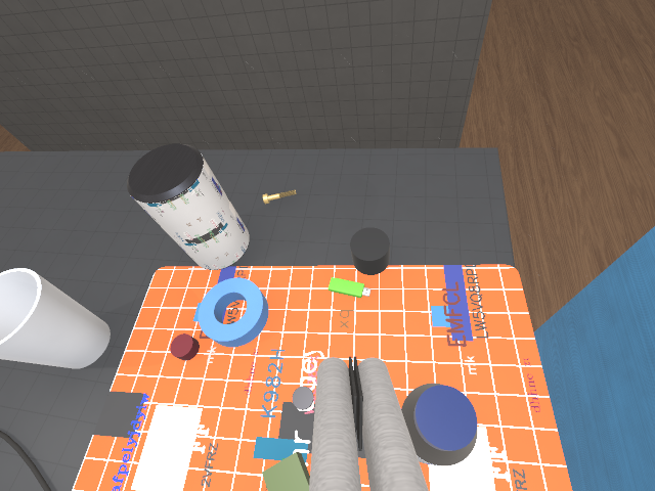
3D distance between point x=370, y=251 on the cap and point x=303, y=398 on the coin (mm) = 140
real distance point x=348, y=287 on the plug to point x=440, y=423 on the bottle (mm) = 167
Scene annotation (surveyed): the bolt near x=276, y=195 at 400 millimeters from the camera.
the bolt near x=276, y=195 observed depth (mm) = 400
